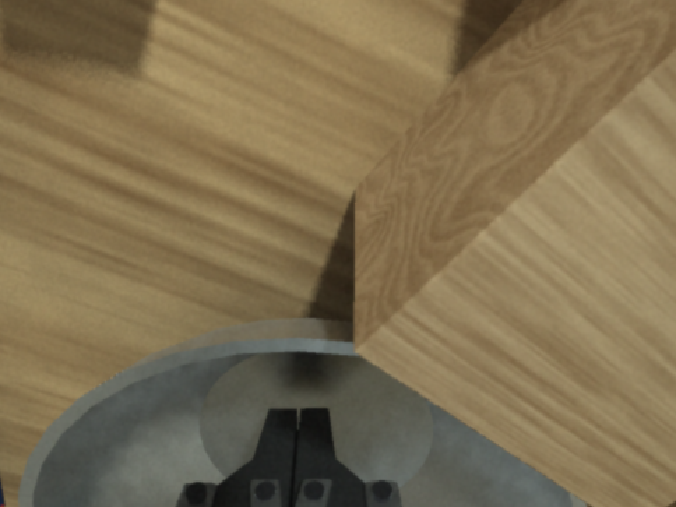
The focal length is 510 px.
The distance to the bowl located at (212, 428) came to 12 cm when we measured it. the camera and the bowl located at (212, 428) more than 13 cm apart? No
